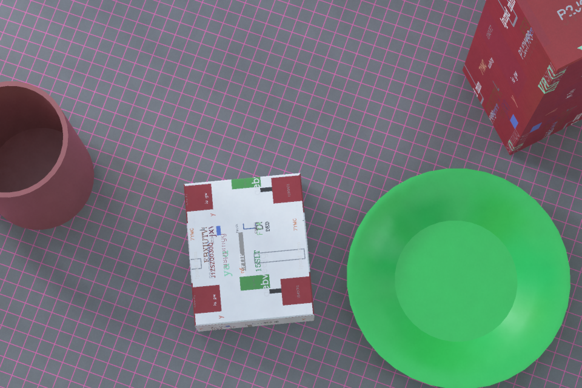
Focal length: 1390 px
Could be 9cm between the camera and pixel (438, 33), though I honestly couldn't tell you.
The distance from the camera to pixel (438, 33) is 95cm.
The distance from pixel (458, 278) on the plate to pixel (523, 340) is 6cm.
